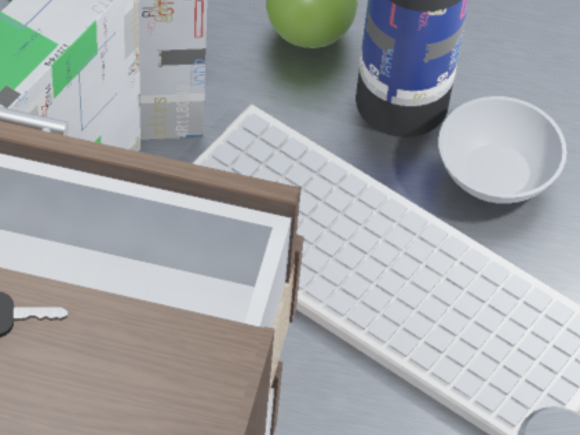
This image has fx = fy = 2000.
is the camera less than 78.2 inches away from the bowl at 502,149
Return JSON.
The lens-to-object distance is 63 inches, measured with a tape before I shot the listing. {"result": true}
